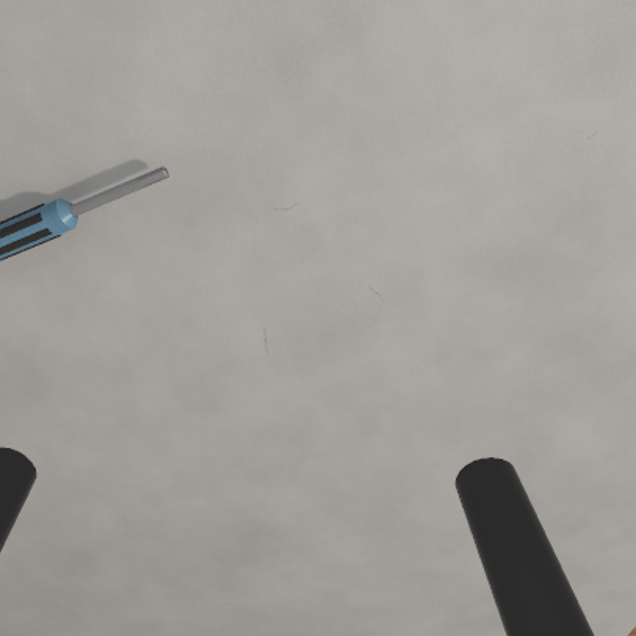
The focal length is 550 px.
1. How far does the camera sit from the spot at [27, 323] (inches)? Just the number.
9.4
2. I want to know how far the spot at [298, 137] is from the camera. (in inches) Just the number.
8
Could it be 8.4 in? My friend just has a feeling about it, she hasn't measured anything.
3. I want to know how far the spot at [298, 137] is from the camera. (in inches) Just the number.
8
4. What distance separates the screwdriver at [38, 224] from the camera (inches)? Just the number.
8
